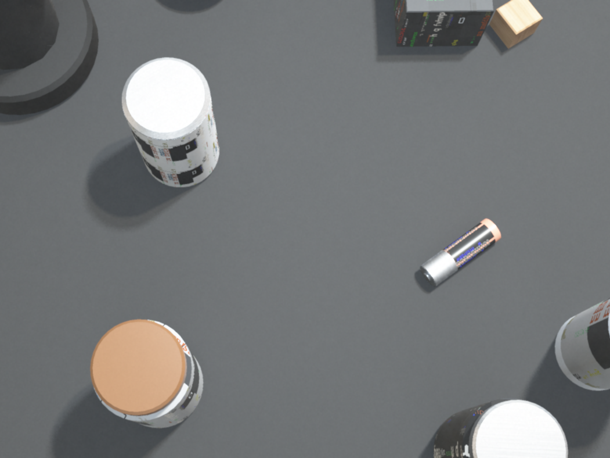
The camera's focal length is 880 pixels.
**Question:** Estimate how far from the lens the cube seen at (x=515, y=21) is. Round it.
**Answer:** ~78 cm

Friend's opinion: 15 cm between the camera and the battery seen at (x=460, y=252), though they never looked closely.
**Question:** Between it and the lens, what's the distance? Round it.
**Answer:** ~73 cm

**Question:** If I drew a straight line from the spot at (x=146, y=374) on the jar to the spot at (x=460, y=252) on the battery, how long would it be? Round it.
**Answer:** ~29 cm

